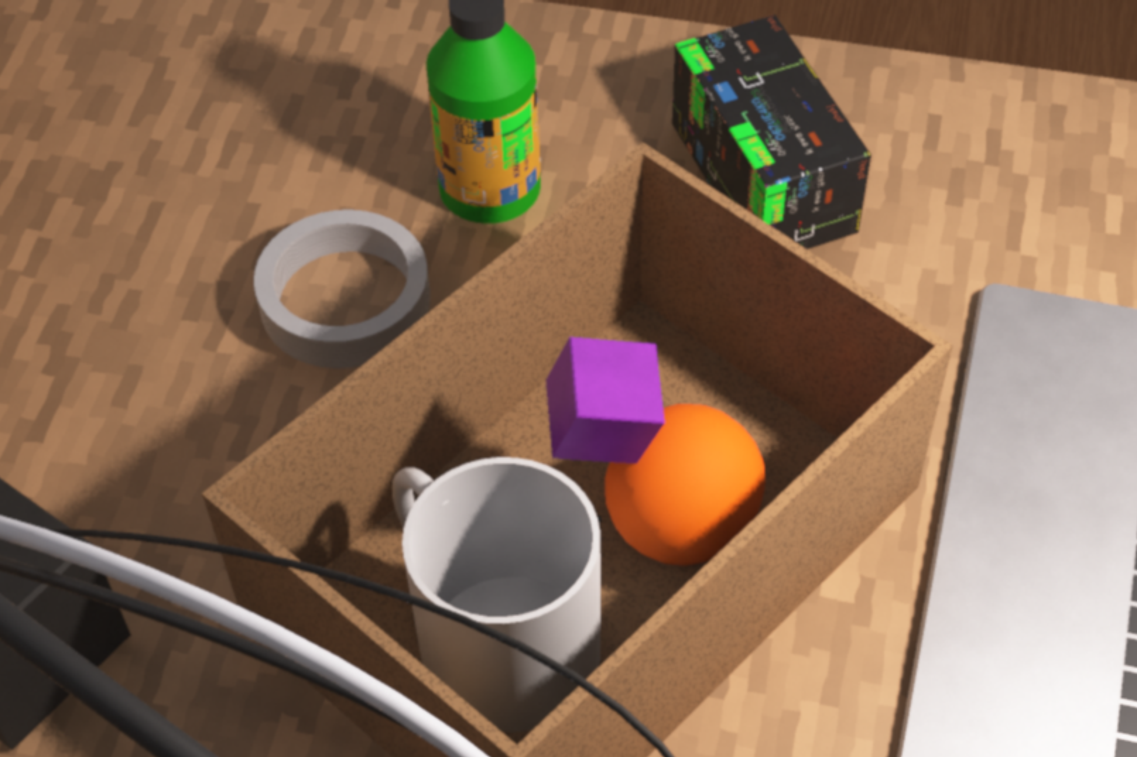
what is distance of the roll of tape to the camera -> 108.1 cm.
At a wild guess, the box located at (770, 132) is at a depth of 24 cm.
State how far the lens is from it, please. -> 105.1 cm.
